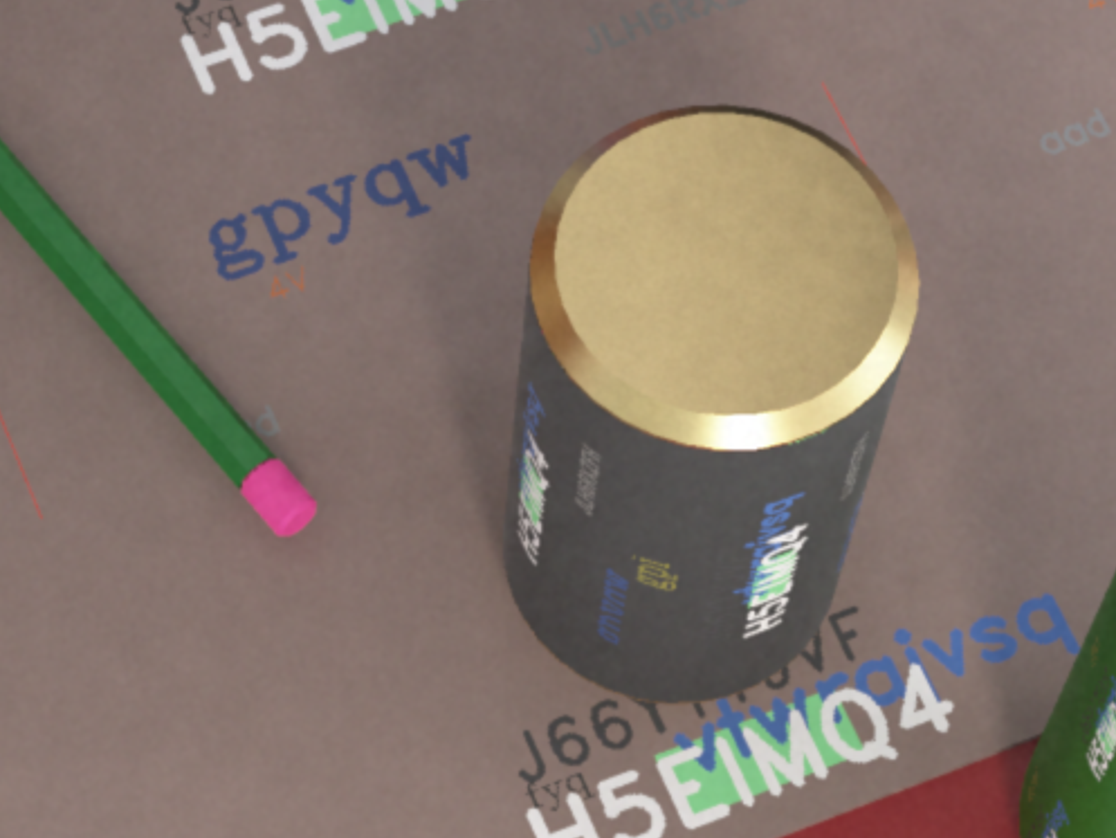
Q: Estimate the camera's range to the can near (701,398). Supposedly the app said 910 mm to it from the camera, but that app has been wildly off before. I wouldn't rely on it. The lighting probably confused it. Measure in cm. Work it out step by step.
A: Actual span ≈ 6.4 cm
Edges: (522, 352), (873, 455)
Span in the image = √((873 - 522)² + (455 - 352)²) = 366 px
Focal length ≈ 3920 px
Depth = focal length × actual span / span in the image = 3920 × 6.4 / 366 = 68.5 cm
